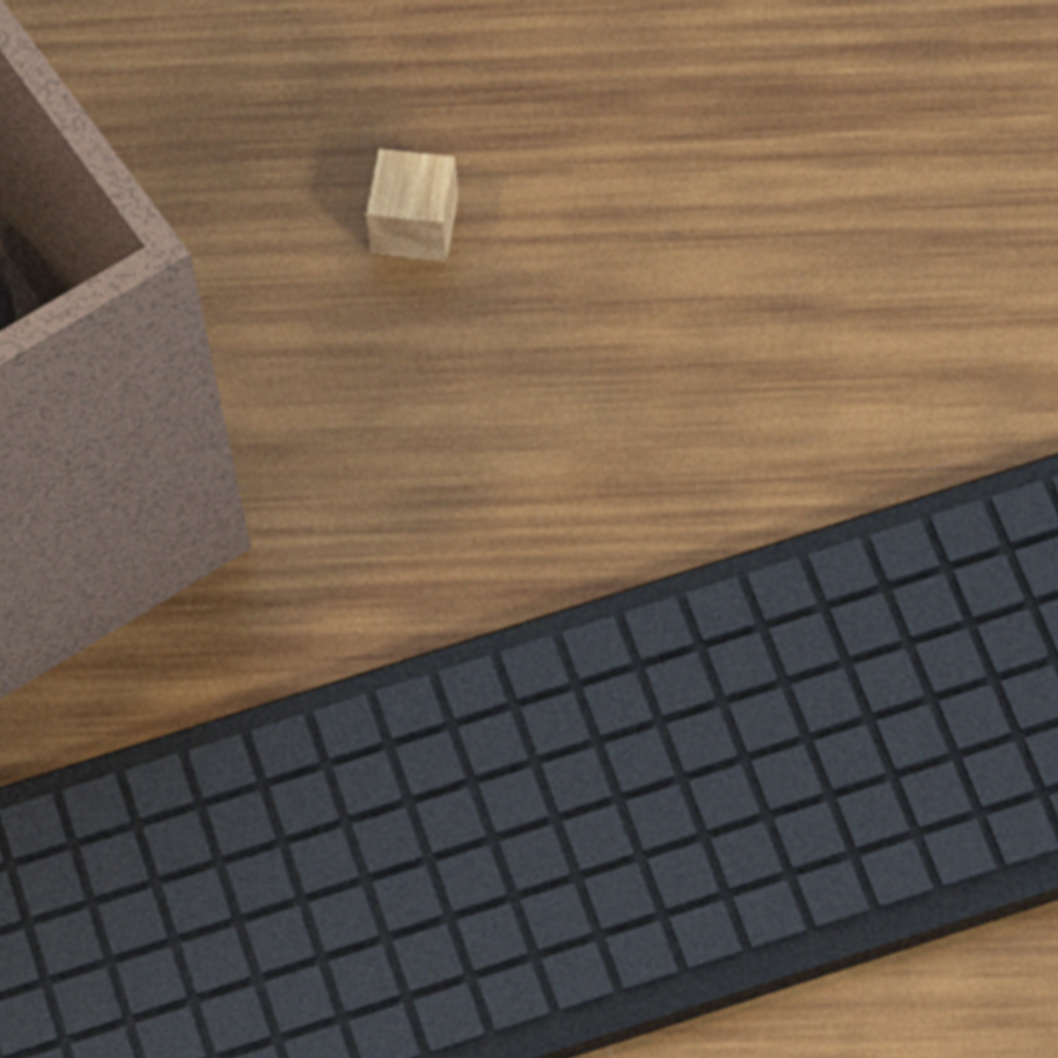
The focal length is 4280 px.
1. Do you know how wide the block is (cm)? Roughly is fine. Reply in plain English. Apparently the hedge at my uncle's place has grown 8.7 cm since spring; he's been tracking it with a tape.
Edge to edge, the block spans 3 cm.
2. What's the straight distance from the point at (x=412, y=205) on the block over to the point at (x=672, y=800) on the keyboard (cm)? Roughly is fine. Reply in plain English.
The Euclidean distance from the point at (x=412, y=205) on the block to the point at (x=672, y=800) on the keyboard measures 21 cm.
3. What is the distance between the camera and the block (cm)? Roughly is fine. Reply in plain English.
The scene depth at the block is 130 cm.
